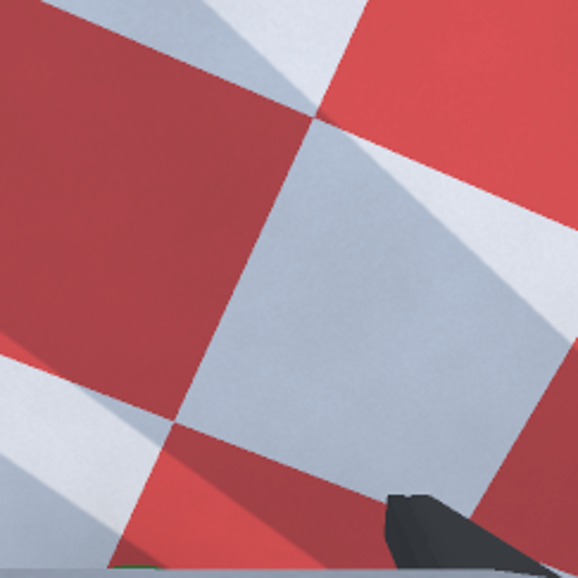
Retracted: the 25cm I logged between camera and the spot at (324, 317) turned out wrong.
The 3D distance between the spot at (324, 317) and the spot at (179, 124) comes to 4cm.
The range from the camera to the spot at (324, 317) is 16cm.
